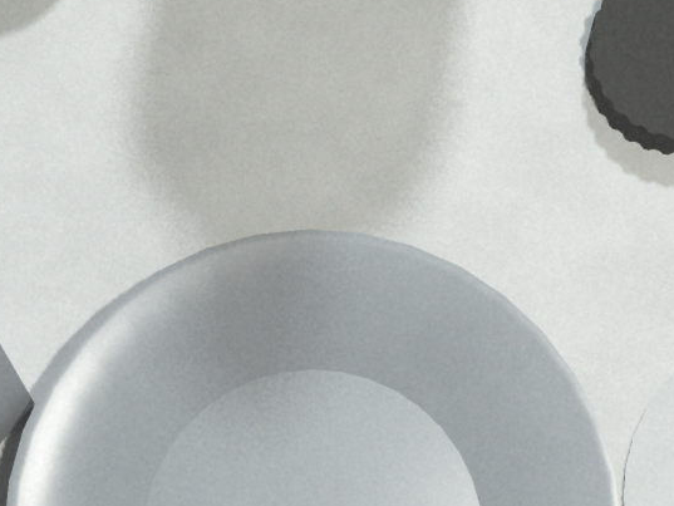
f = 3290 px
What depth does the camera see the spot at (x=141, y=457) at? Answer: About 32.7 inches.
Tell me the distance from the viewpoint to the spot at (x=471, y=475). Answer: About 32.8 inches.
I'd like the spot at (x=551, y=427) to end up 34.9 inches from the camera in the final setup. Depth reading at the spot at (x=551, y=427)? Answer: About 32.5 inches.
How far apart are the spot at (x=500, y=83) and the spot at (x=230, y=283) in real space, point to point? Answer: About 3.6 inches.
